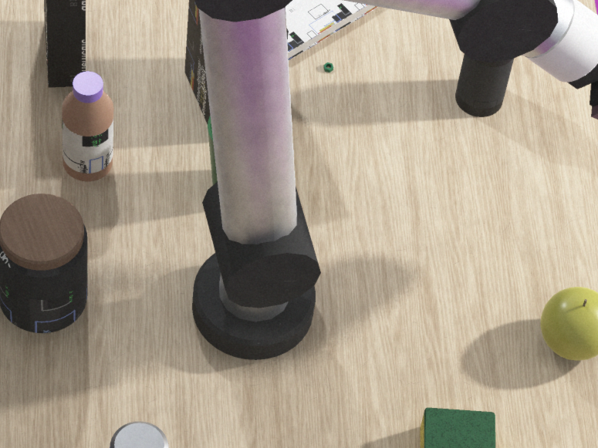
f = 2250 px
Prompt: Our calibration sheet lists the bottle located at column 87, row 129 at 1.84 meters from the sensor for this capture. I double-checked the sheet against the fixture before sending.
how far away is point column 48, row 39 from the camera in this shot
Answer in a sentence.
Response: Relative to the camera, point column 48, row 39 sits at a depth of 1.9 meters.

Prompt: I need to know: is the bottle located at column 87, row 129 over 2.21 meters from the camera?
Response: no

